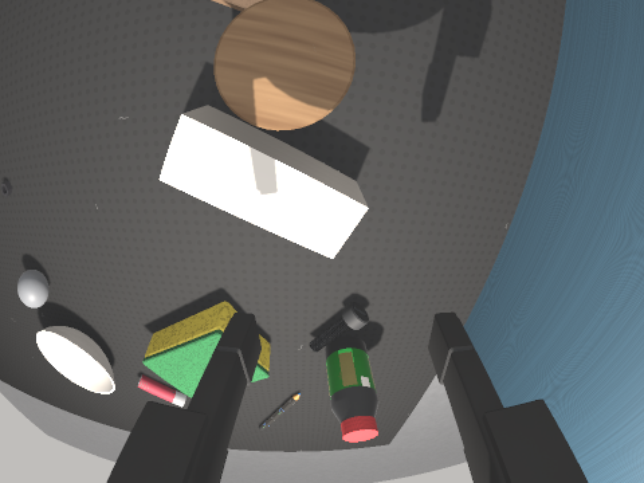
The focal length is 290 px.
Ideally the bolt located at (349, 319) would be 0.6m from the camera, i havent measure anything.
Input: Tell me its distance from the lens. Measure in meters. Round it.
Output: approximately 0.23m
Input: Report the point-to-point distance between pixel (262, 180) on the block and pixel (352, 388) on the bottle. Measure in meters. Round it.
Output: approximately 0.18m
